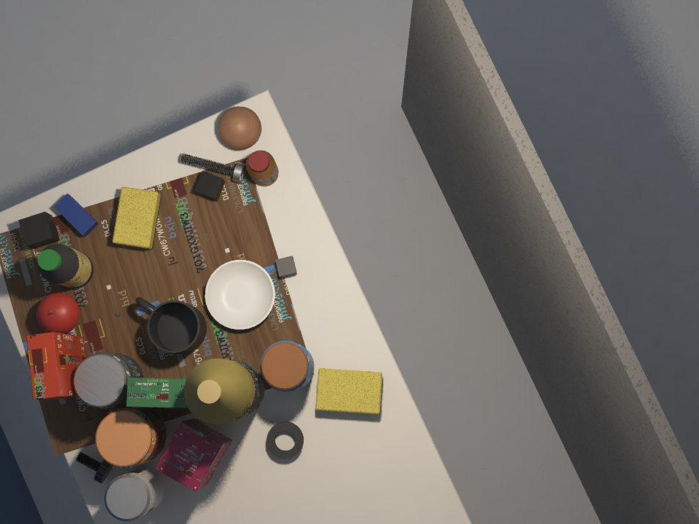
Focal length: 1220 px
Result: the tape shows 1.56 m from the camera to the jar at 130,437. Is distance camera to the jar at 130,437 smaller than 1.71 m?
Yes

